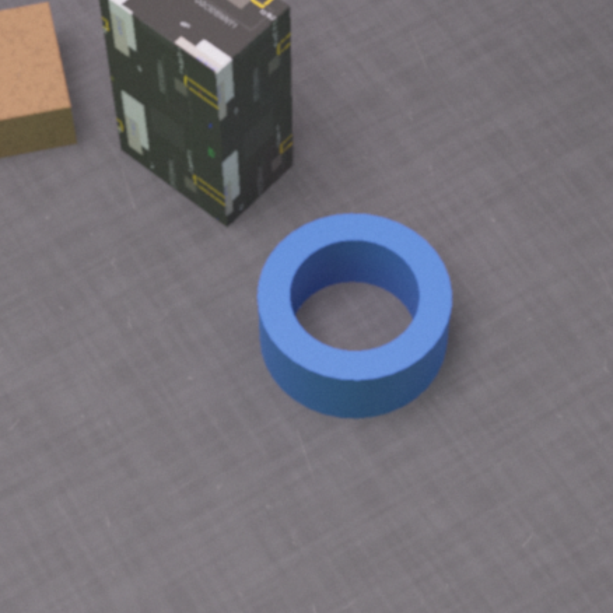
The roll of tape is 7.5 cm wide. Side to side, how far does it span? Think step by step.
Physical size = 7.5 cm, as given
So the width is 7.5 cm.
